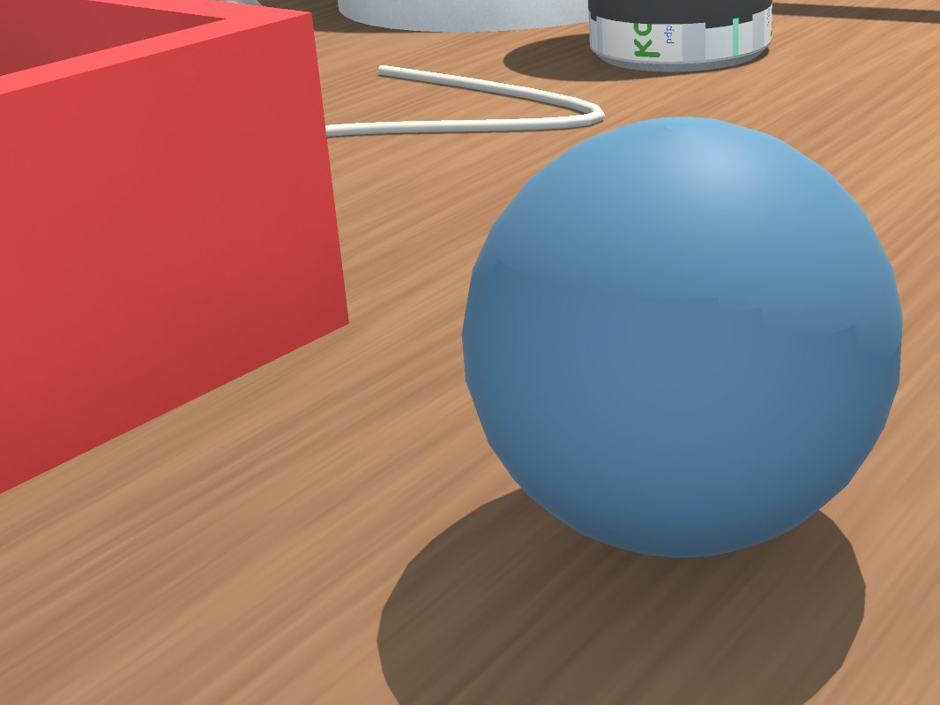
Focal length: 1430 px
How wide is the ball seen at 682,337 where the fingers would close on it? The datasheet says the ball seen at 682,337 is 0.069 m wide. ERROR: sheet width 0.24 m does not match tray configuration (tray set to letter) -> 0.069 m wide.
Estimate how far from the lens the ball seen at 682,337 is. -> The depth is 0.203 m.
